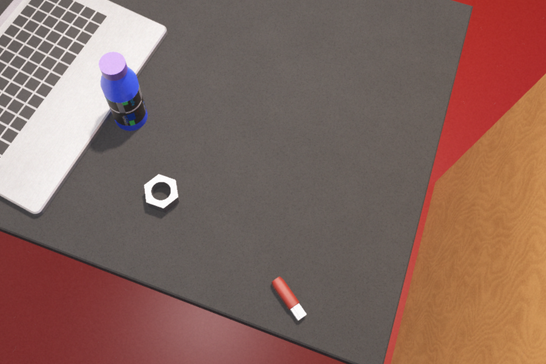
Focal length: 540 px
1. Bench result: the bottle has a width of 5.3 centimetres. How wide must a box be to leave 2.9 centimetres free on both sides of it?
11.1 centimetres
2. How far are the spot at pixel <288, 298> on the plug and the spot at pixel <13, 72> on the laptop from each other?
around 59 centimetres
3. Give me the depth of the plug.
around 77.4 centimetres
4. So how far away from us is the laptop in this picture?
around 91.5 centimetres
